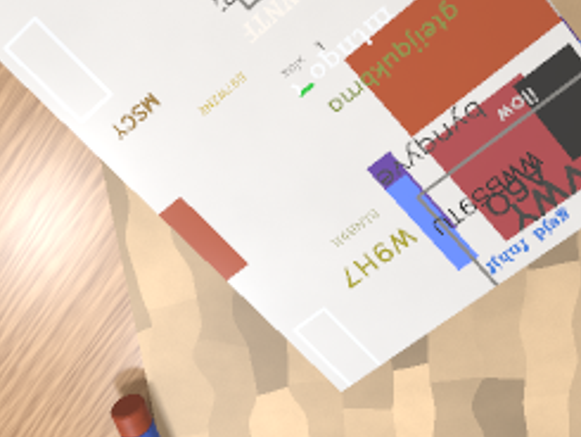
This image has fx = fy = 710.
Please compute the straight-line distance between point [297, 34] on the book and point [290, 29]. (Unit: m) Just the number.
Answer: 0.003
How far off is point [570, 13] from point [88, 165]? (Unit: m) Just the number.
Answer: 0.209
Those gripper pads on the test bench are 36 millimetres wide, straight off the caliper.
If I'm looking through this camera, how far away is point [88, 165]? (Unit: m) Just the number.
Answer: 0.306
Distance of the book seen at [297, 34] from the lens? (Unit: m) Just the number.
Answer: 0.266
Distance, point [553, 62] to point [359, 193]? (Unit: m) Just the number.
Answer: 0.089
